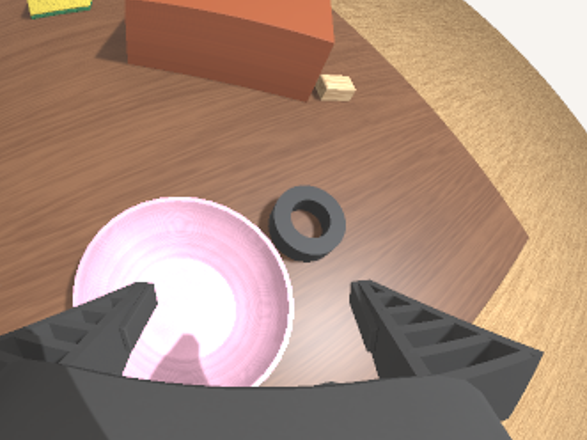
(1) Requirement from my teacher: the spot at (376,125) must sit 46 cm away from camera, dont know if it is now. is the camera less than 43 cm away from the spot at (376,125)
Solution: yes
